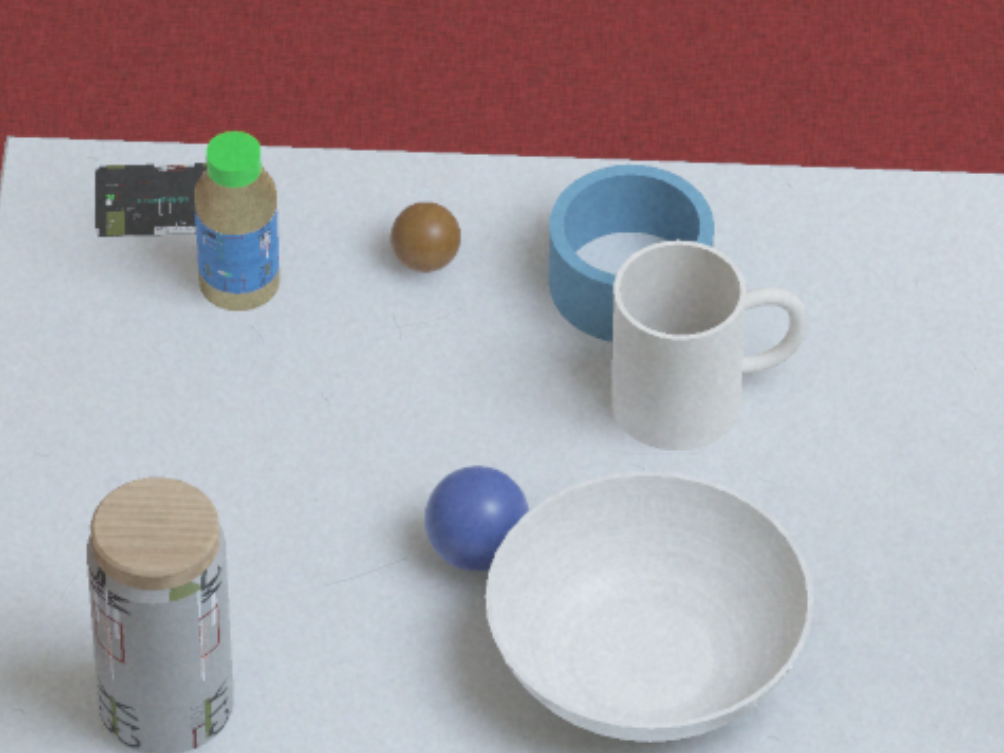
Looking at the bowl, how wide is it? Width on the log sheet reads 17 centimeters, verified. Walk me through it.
Actual span = 17.0 cm, as given
So the width is 17.0 cm.
